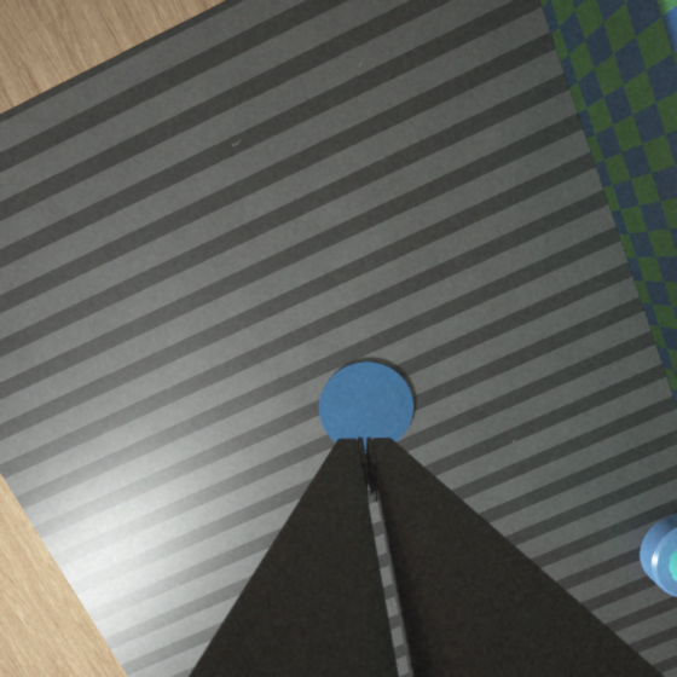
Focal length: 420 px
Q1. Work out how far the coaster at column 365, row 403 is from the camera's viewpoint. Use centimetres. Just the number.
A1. 43

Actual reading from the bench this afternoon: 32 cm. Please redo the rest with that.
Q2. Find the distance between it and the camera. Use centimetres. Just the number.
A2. 32

